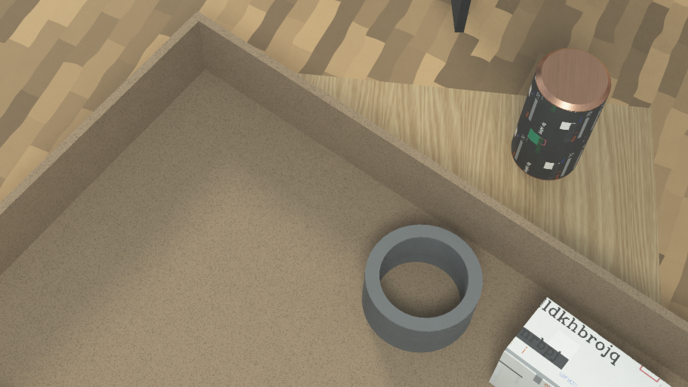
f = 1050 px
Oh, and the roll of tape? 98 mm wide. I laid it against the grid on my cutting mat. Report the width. 98 mm.
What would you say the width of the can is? 64 mm.
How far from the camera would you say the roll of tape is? 927 mm.
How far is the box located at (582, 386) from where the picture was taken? 828 mm.
